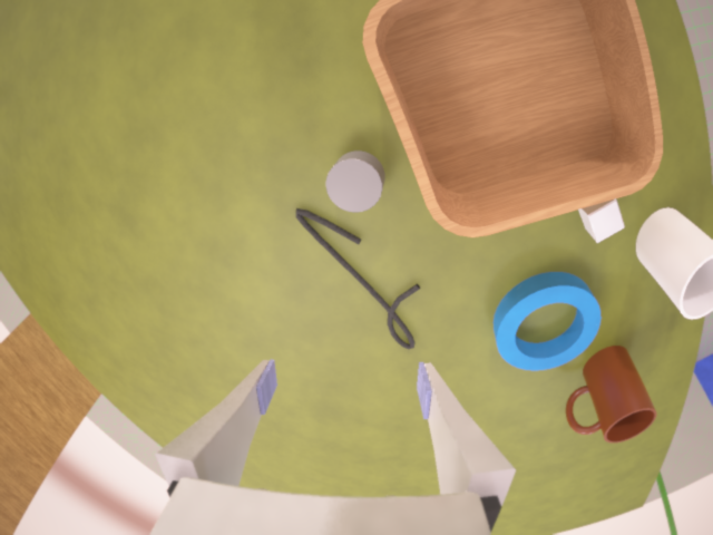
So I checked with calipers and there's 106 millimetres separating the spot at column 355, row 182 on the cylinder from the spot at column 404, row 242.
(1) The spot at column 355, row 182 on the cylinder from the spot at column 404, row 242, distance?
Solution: 106 millimetres
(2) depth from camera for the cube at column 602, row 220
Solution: 320 millimetres
